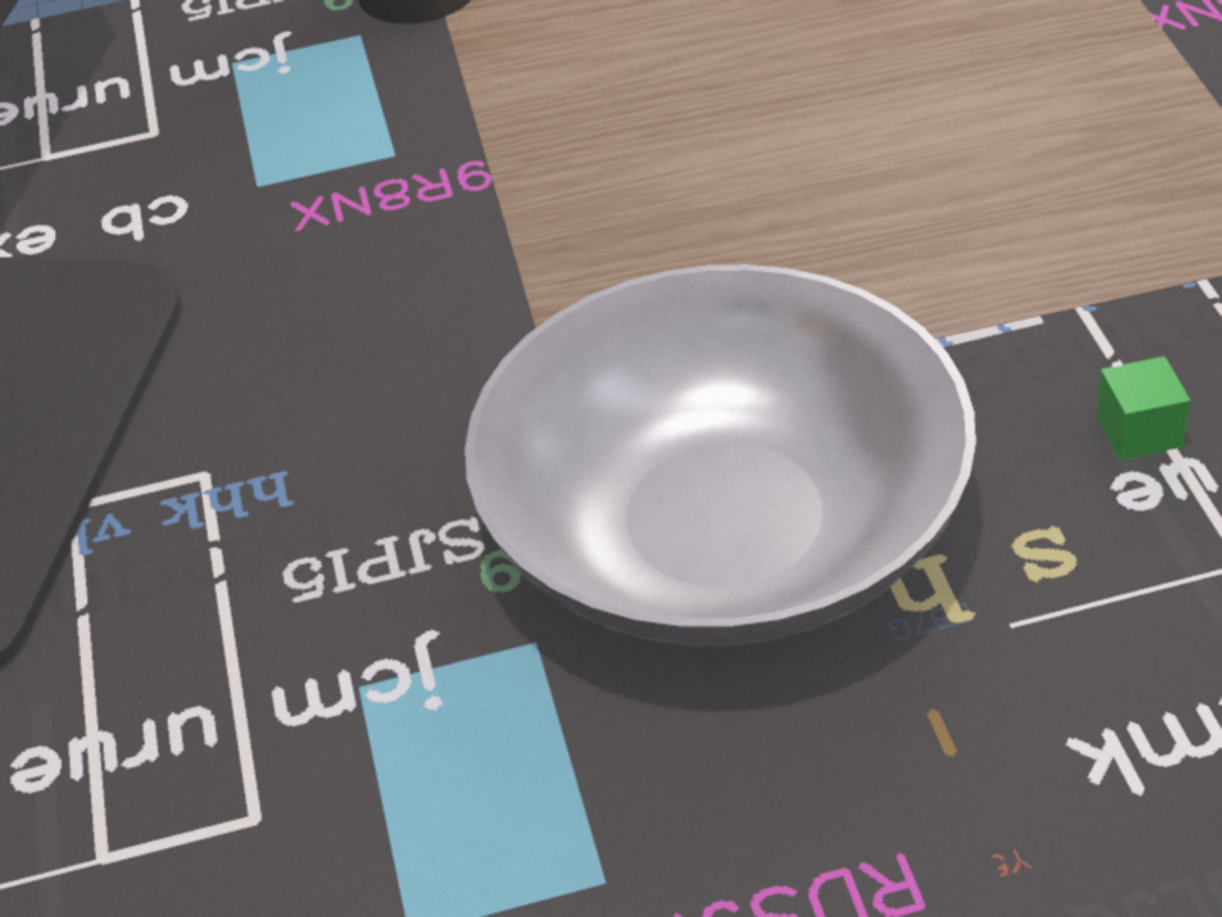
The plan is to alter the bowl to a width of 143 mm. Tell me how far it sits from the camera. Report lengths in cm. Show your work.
Physical size: about 17.0 cm
Endpoints: (466, 454), (972, 454)
Apparent size = 972 - 466 = 506 px
Focal length: about 2030 px
Depth = focal length * physical size / apparent size = 2030 * 17.0 / 506 = 68.2 cm
